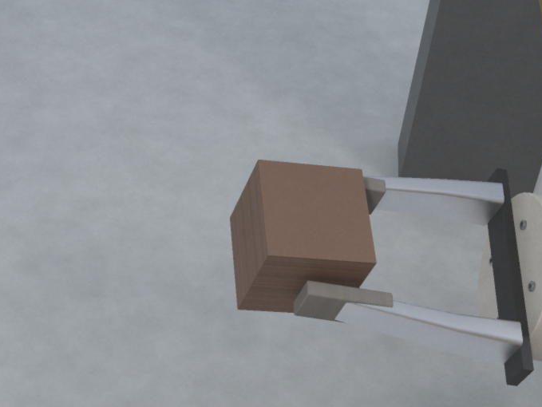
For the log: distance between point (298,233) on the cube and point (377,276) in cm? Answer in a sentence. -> In the real scene, point (298,233) on the cube and point (377,276) are separated by 154.3 cm, point to point.
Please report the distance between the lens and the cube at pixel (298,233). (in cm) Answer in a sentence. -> The scene depth at the cube at pixel (298,233) is 53.4 cm.
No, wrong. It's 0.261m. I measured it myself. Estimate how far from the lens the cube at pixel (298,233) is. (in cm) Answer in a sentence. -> The cube at pixel (298,233) is at a depth of 26.1 cm.
